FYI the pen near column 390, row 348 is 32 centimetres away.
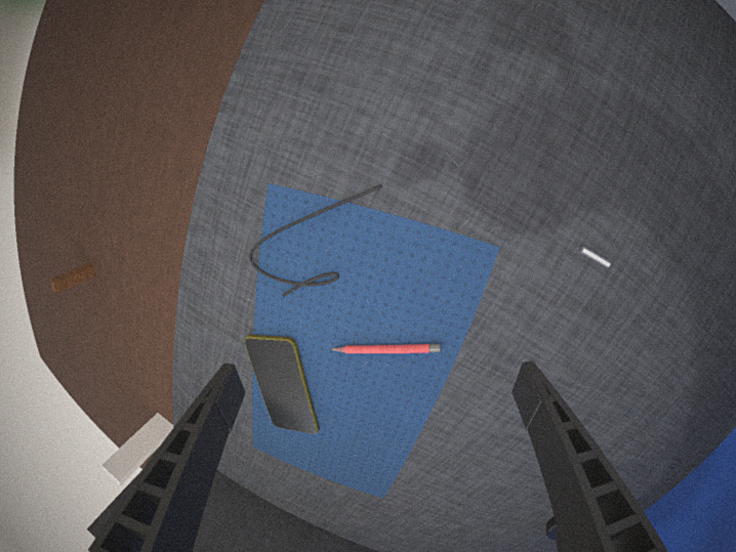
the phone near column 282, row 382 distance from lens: 37.5 centimetres
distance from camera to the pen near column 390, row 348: 32 centimetres
